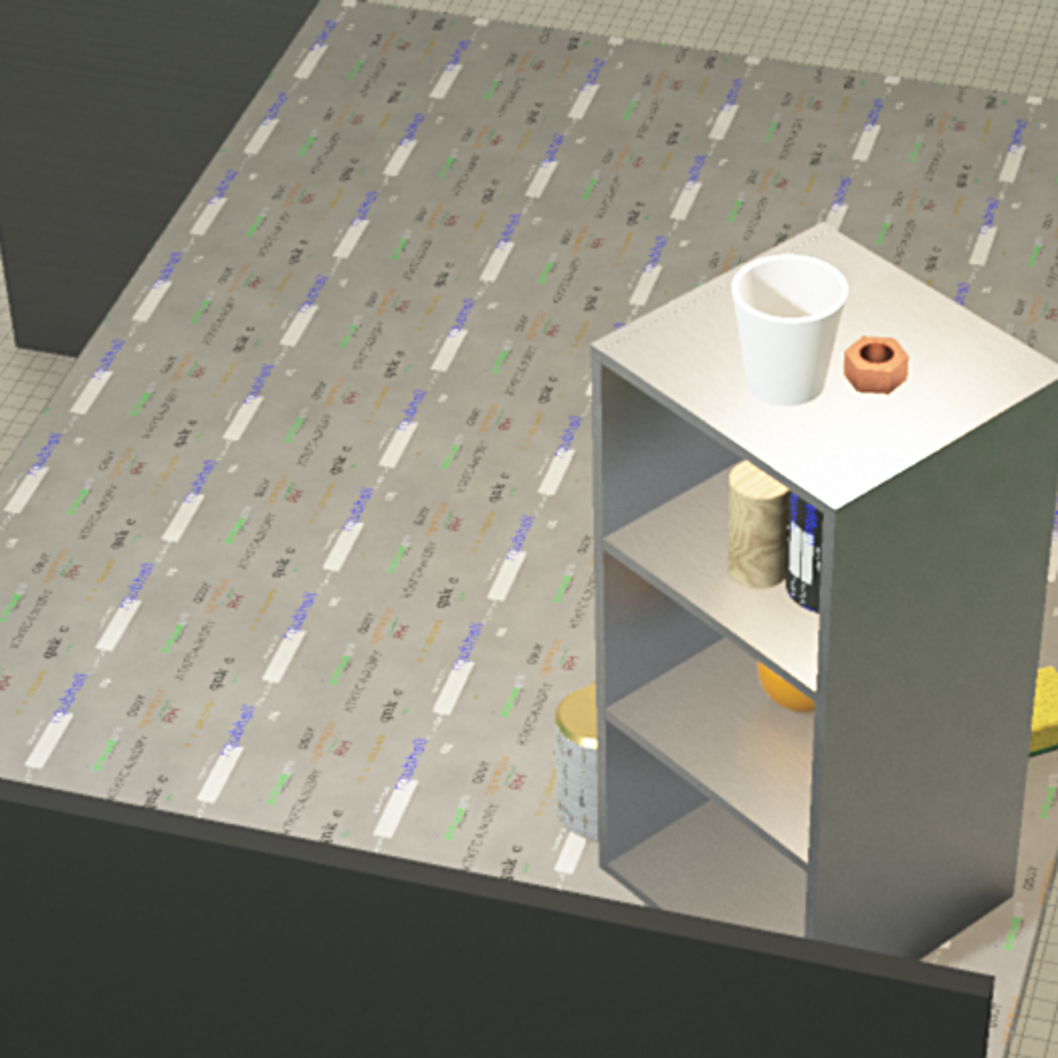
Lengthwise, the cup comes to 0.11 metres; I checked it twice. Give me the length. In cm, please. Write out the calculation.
Real size ≈ 11.0 cm, as given
There's nothing to calculate: the length is 11.0 cm.
